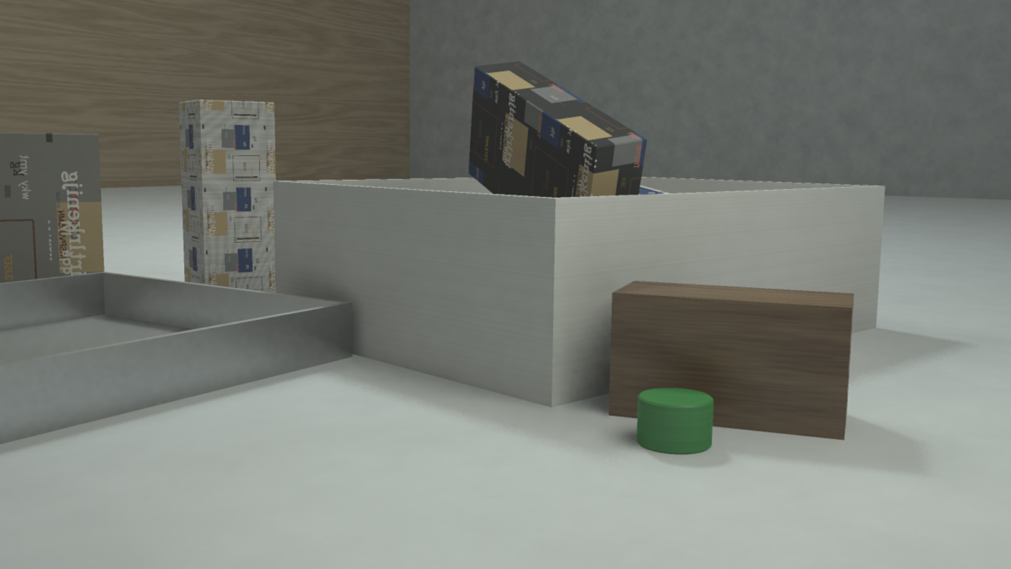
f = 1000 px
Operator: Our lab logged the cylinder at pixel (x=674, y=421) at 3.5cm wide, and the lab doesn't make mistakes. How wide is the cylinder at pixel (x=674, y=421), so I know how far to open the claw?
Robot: 3.5cm.
